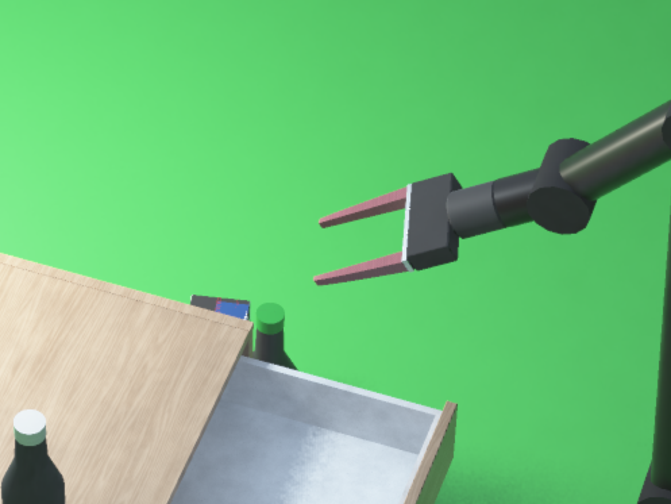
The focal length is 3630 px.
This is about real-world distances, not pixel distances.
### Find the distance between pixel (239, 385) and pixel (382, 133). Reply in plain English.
About 0.7 m.

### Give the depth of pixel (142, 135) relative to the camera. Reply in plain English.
Around 4.39 m.

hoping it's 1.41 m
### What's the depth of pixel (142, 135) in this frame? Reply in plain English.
Pixel (142, 135) sits about 4.39 m away.

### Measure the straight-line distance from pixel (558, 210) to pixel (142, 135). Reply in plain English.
Roughly 0.89 m in a straight line.

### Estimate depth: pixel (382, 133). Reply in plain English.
4.4 m.

